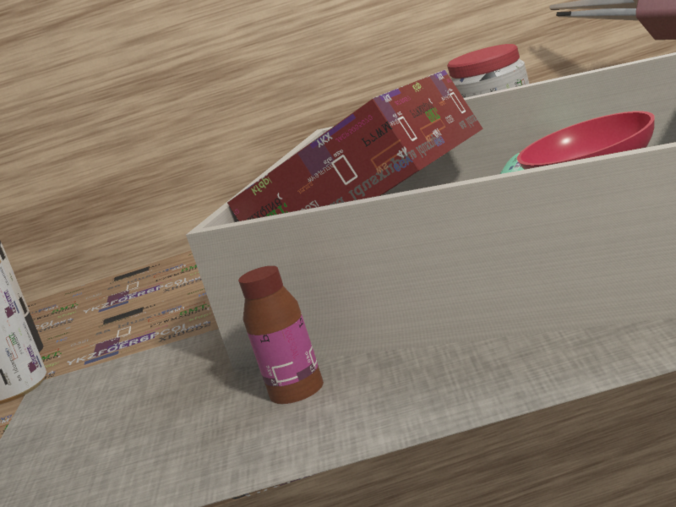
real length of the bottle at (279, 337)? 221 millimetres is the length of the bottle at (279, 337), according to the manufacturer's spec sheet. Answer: 221 millimetres.
